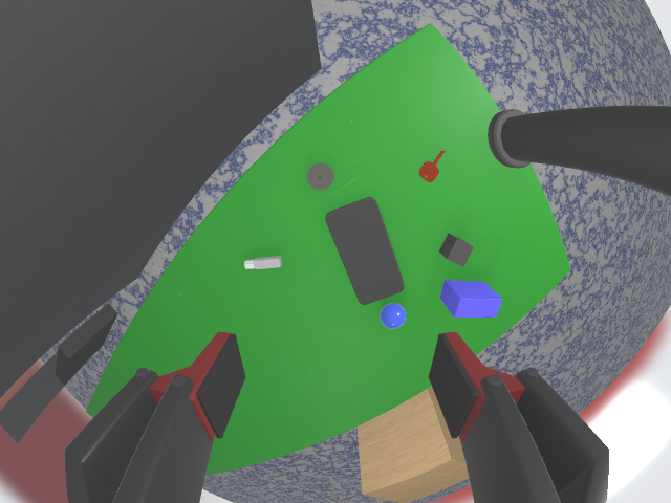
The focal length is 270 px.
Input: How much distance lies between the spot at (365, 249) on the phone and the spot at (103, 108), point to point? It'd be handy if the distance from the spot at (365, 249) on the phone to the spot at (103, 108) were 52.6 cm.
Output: 52.9 cm
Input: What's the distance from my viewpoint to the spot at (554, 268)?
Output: 39 cm
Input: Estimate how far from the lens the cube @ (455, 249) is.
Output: 34.3 cm
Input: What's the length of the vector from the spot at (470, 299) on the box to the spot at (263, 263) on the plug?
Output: 29.7 cm
